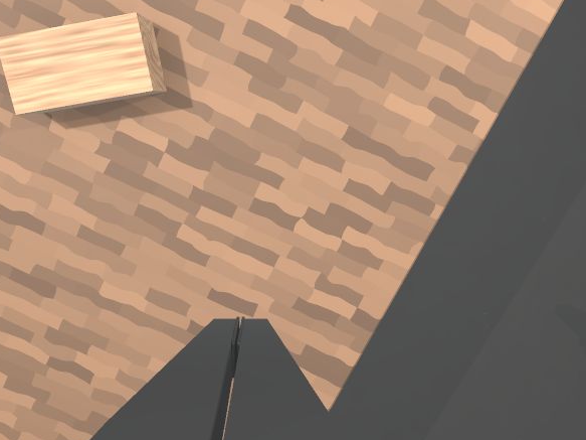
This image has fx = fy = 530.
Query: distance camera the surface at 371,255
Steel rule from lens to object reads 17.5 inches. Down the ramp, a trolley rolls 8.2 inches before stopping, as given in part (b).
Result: 17.5 inches.
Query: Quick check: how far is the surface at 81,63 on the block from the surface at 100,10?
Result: 2.4 inches.
